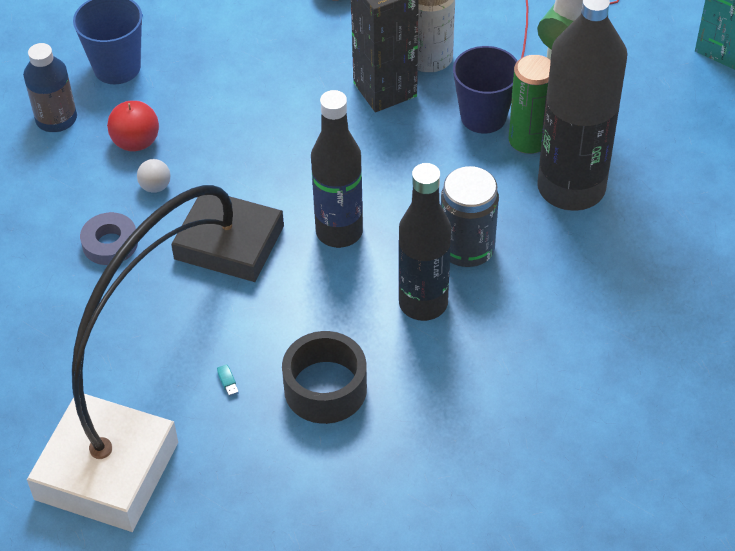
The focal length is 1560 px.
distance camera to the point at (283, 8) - 2.22 metres
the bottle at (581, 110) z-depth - 1.83 metres
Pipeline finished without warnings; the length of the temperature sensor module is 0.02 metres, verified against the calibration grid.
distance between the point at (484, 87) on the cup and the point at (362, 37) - 0.18 metres
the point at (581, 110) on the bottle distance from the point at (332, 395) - 0.45 metres
